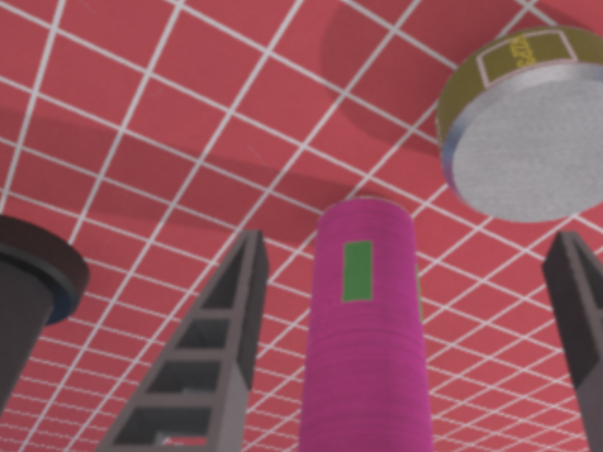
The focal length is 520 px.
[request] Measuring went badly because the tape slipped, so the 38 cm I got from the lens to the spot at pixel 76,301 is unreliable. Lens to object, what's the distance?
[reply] about 33.4 cm
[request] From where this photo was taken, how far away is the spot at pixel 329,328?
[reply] about 22.6 cm
